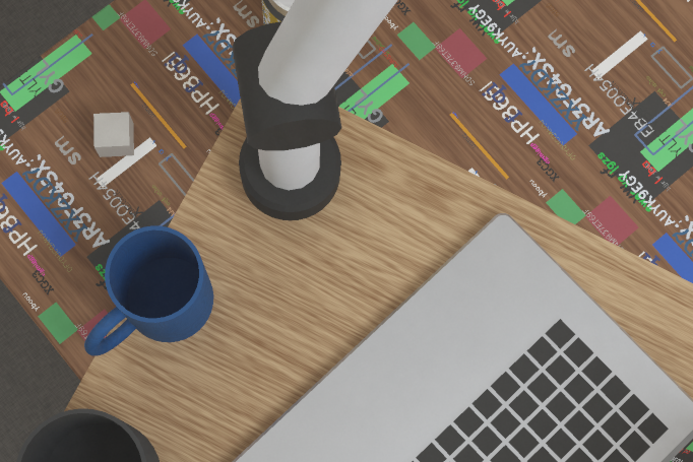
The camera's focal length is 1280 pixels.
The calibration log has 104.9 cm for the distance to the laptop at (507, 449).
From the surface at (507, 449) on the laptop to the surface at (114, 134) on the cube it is 42.2 cm.
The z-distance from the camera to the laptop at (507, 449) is 104.9 cm.
